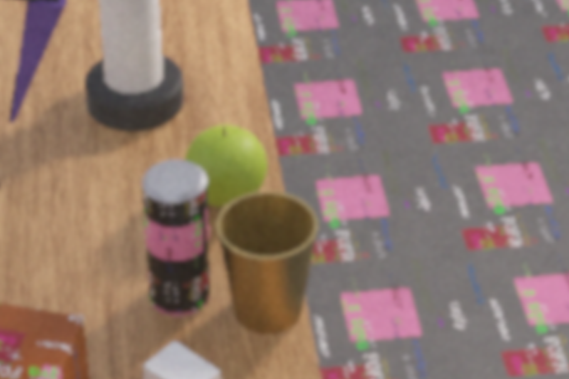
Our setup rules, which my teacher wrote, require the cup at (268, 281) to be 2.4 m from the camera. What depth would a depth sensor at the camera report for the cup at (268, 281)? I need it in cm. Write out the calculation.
Actual size: about 11.6 cm
Edge pixels: (267, 191), (267, 333)
Apparent size = 333 - 191 = 142 px
Focal length: about 1660 px
Depth = focal length * actual size / apparent size = 1660 * 11.6 / 142 = 135.6 cm
